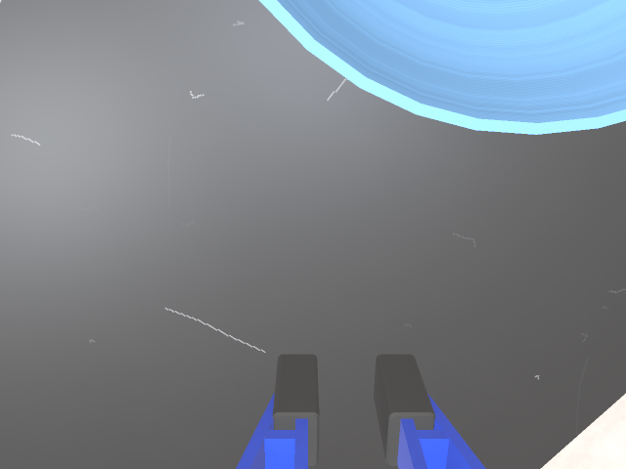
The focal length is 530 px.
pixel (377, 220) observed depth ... 0.2 m
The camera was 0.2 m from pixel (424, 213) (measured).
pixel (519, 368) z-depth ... 0.22 m
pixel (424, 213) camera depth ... 0.2 m
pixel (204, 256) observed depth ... 0.2 m
